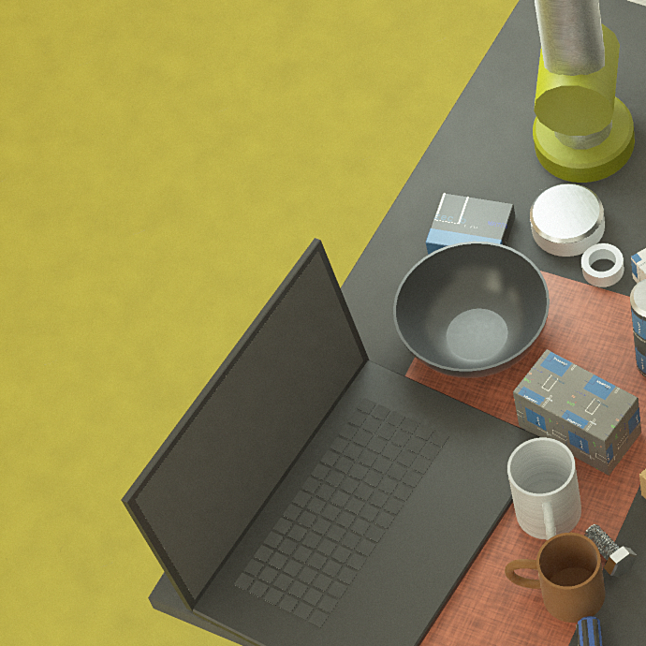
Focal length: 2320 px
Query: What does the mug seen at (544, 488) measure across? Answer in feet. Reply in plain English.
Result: 0.2 ft
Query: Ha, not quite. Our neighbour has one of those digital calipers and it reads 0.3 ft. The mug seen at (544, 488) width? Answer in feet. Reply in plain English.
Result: 0.3 ft wide.
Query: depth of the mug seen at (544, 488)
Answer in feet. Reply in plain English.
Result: That's 11.1 ft.
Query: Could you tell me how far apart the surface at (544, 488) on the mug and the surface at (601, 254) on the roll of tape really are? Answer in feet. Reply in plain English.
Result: It comes to 1.4 ft.
